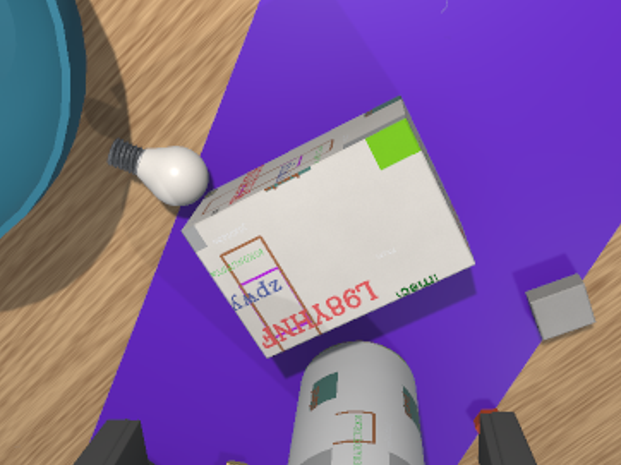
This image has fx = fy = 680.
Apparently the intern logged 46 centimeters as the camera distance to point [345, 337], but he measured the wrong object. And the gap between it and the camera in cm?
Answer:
37.7 centimetres
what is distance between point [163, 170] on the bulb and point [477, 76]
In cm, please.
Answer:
15.2 centimetres
